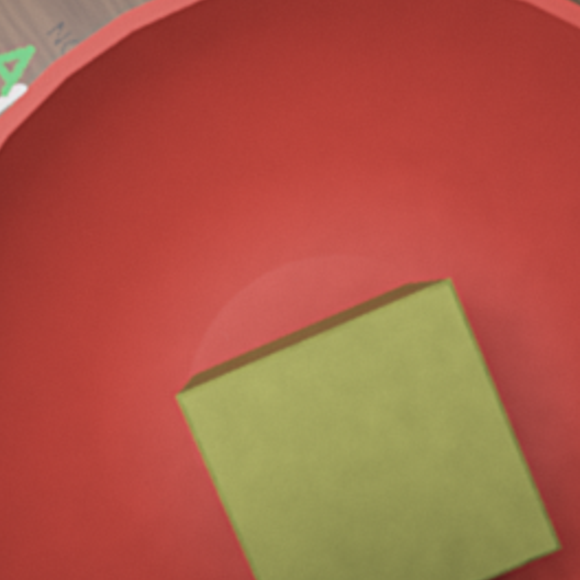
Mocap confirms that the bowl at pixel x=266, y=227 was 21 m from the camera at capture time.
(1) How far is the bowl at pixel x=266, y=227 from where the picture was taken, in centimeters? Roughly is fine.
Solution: That 21 m doesn't fit this picture. I'd estimate 21 cm.
